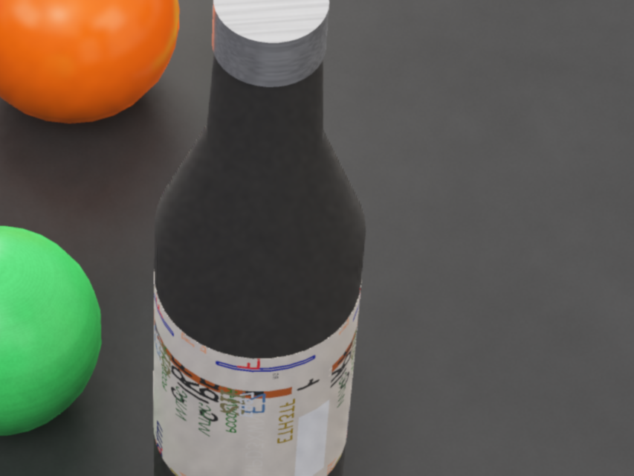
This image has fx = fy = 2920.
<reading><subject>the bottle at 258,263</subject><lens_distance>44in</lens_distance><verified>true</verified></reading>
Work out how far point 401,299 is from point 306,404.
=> 7.8in
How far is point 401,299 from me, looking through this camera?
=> 54.3in
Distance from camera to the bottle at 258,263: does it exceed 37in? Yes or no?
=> yes
